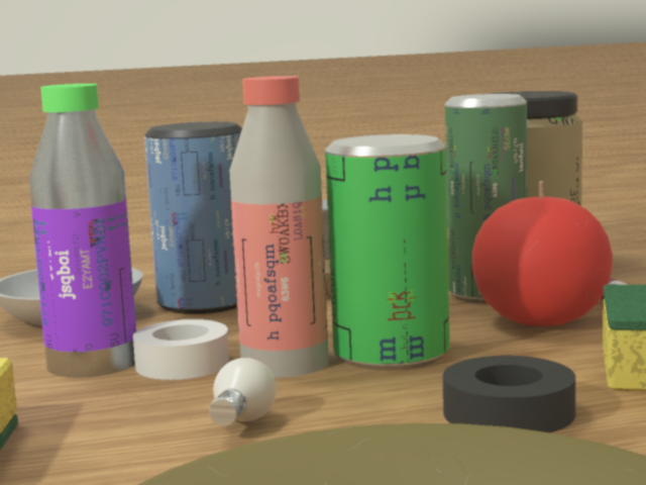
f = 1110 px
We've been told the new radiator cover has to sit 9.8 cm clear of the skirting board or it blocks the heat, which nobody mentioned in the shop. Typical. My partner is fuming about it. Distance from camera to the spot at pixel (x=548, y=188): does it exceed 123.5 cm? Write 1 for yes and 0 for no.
0
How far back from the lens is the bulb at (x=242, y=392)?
51.6 cm.
